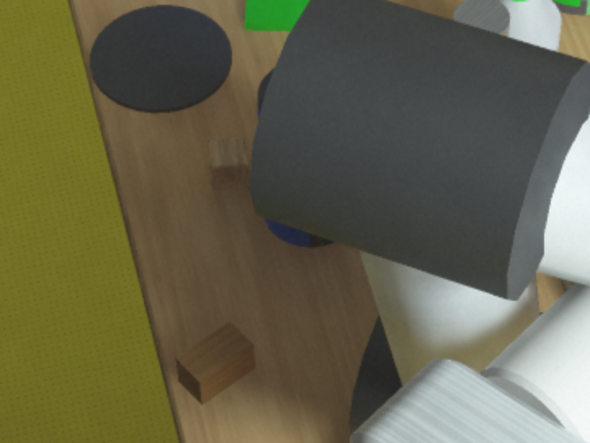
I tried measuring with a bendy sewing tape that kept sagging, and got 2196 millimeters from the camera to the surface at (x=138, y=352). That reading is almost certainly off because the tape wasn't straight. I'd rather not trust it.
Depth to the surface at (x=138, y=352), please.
About 2382 millimeters.
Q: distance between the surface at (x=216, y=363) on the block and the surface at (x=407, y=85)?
About 510 millimeters.
